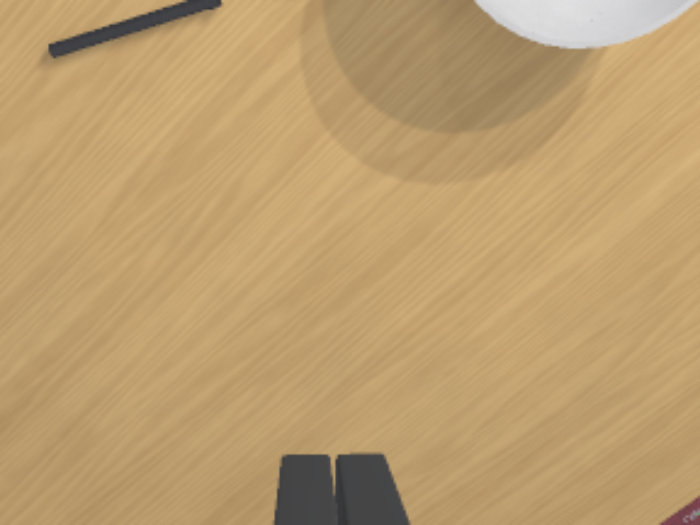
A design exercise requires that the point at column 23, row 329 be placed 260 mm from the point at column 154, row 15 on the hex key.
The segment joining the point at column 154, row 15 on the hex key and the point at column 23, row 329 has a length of 196 mm.
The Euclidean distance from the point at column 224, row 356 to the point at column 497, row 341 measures 161 mm.
